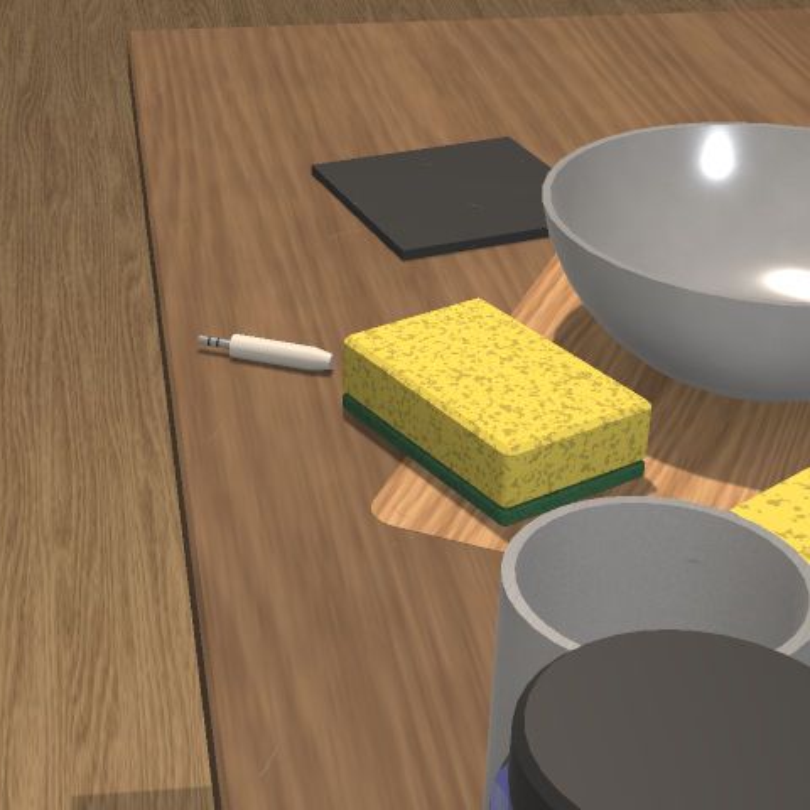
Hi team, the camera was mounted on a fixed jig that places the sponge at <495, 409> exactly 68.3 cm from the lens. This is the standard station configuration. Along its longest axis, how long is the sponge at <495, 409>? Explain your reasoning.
Depth = 68.3 cm (from the question)
Endpoints: (361, 332), (613, 486)
Apparent span = √((613 − 361)² + (486 − 332)²) = 295 px
Focal length ≈ 1850 px
True span = depth × apparent span / focal length = 68.3 × 295 / 1850 = 10.9 cm
